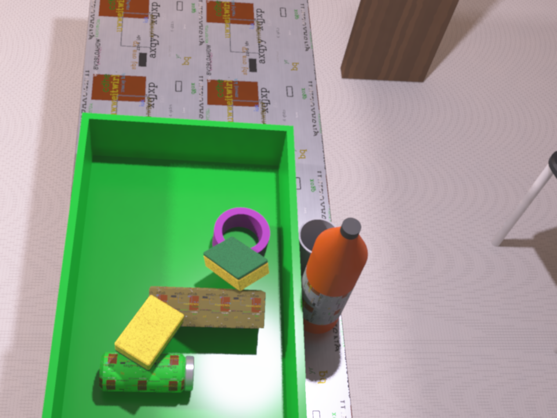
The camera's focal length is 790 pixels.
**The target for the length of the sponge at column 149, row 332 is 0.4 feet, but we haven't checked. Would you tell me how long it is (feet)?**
about 0.3 feet

